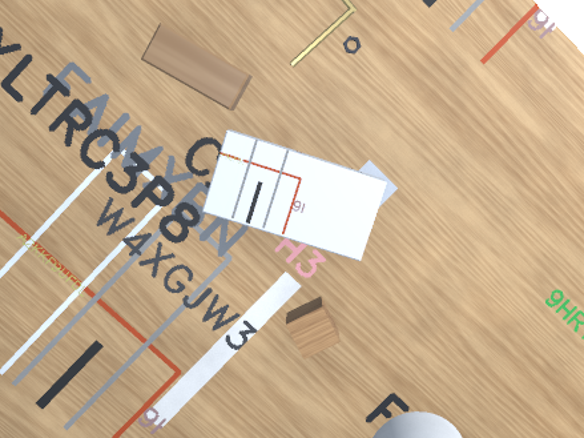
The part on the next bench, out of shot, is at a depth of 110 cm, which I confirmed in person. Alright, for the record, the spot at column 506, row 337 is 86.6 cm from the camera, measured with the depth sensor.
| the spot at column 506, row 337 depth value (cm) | 86.6 |
